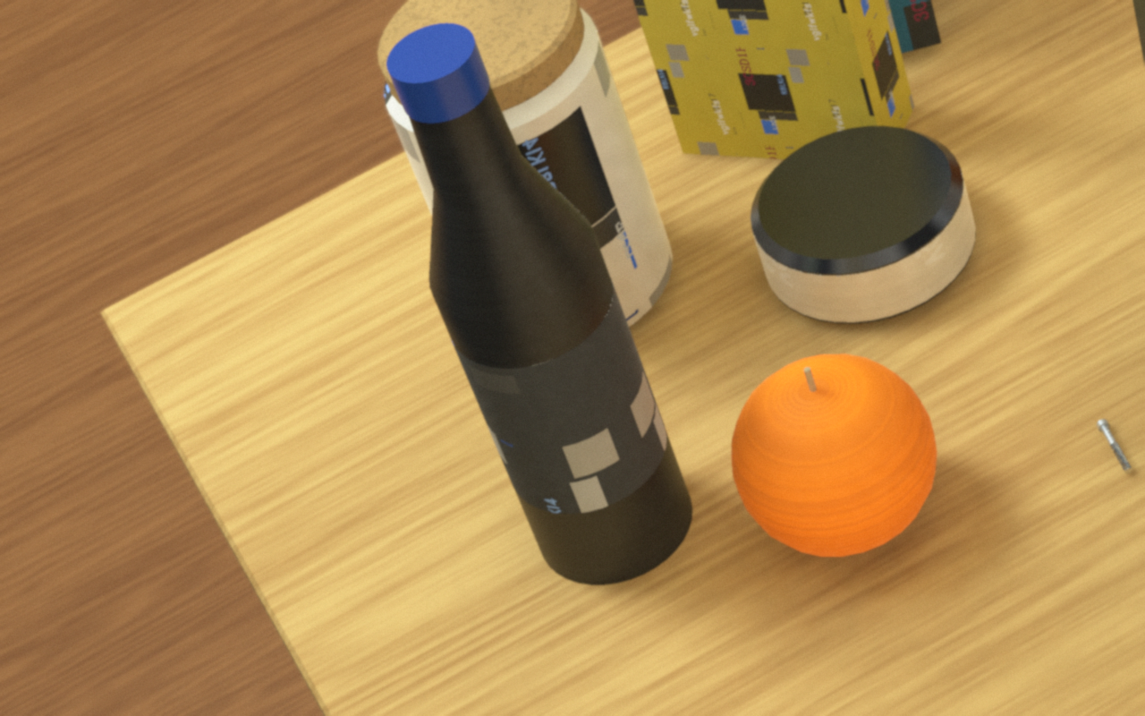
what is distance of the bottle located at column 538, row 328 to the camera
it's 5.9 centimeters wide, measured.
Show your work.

Actual span ≈ 5.9 cm (as stated)
Edge pixels: (450, 335), (607, 270)
Span in the image = √((607 − 450)² + (335 − 270)²) = 170 px
Focal length ≈ 2910 px
Distance = focal length × actual span ÷ span in the image = 2910 × 5.9 ÷ 170 = 101.0 cm
